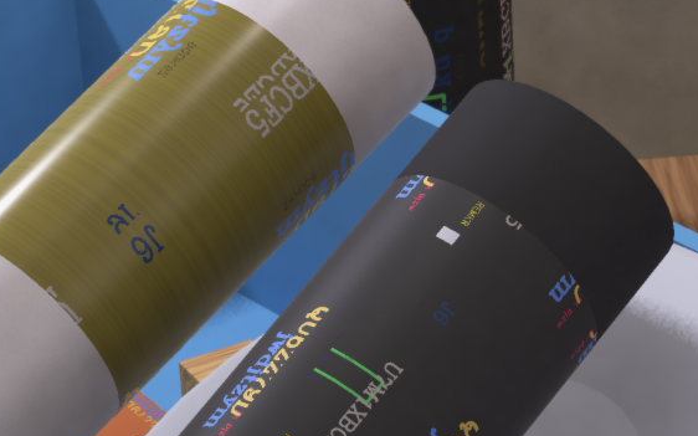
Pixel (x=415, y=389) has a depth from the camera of 0.98 metres.
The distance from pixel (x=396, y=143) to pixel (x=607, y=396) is 0.21 metres.
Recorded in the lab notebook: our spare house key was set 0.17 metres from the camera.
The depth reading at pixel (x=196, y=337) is 1.36 metres.
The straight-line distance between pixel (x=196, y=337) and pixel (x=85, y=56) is 0.13 metres.
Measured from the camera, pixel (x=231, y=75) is 1.08 metres away.
